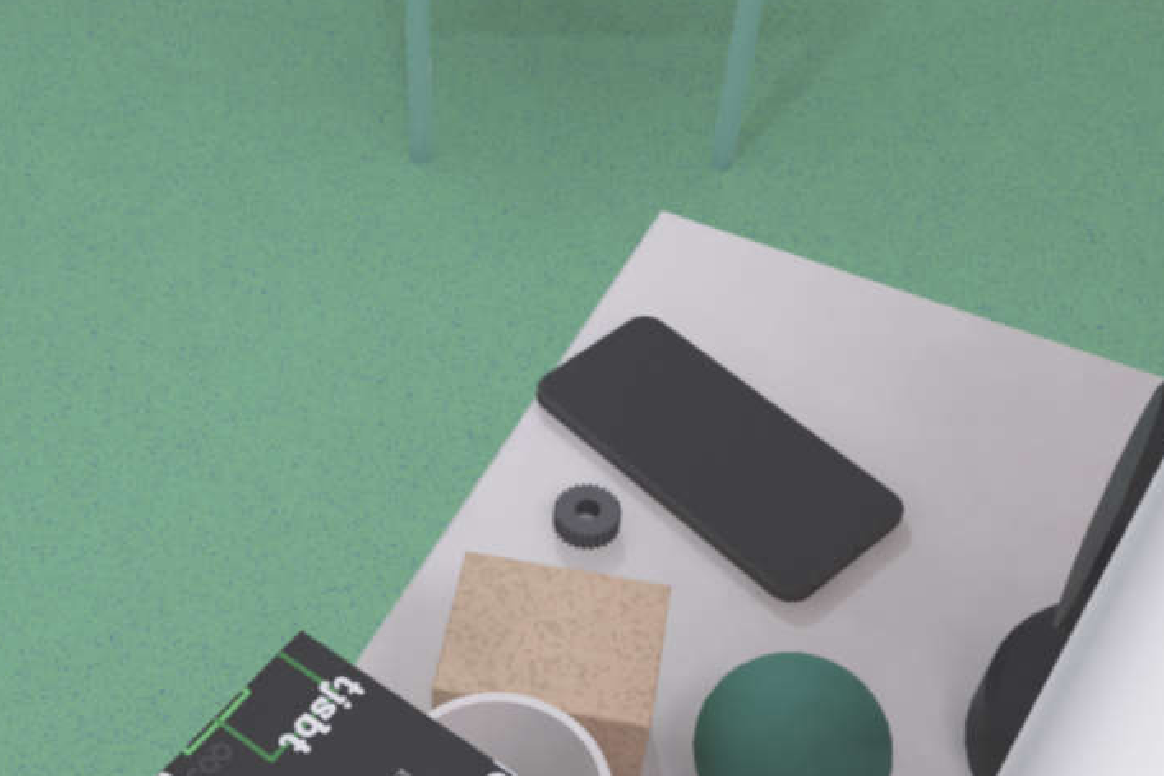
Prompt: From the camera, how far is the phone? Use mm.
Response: Looks like 646 millimeters.

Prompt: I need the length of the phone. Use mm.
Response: My estimate is 152 millimeters.

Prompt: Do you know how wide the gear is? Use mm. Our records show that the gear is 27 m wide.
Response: That 27 m doesn't fit this picture. I'd estimate 27 millimeters.

